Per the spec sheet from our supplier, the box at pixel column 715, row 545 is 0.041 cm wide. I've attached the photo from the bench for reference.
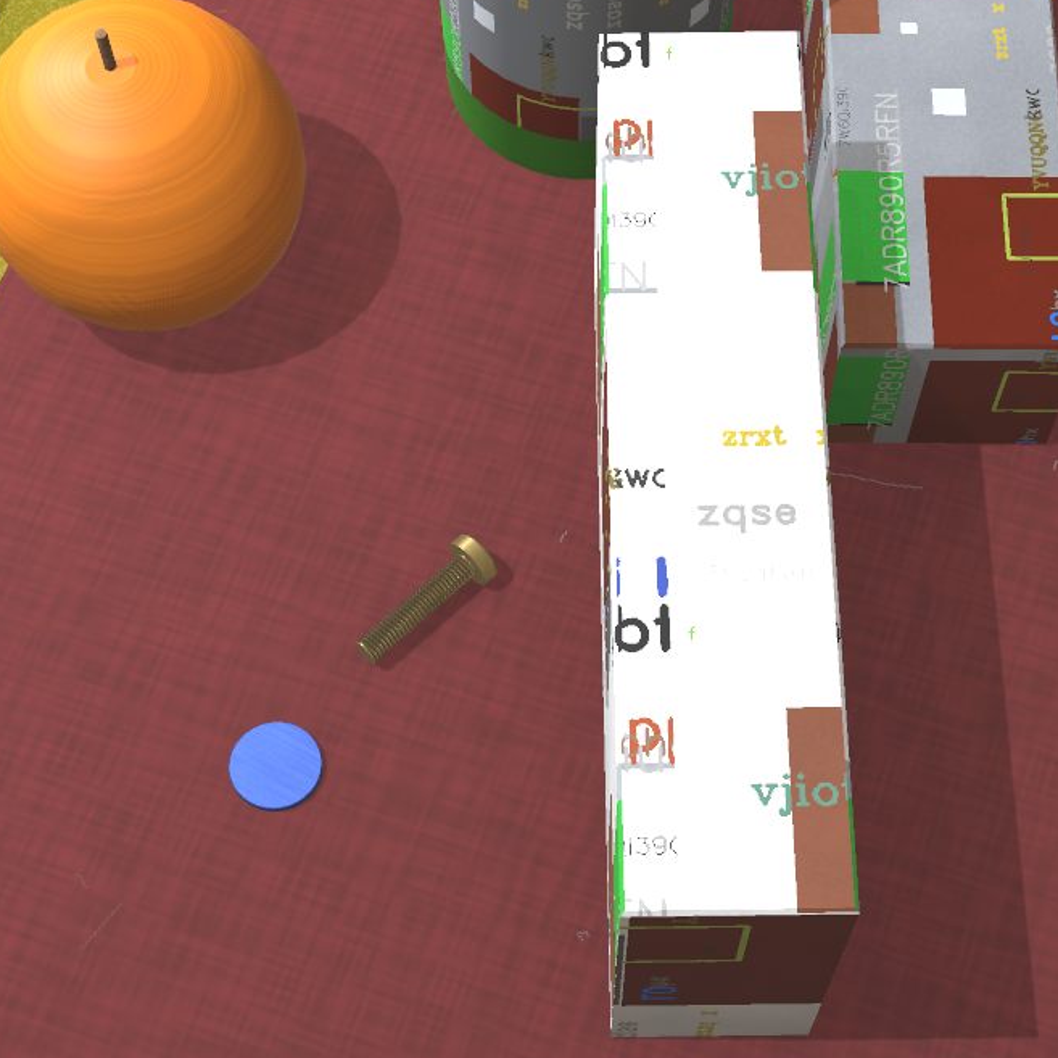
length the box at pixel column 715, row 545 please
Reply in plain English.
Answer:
That's around 0.196 metres.
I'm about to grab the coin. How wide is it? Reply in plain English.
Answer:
It measures about 0.02 metres.
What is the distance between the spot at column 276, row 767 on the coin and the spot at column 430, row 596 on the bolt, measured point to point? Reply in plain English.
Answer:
Estimated: 0.049 metres.
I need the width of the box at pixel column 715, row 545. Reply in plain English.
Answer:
About 0.041 metres, going by the photo. Is 0.041 cm a typo?
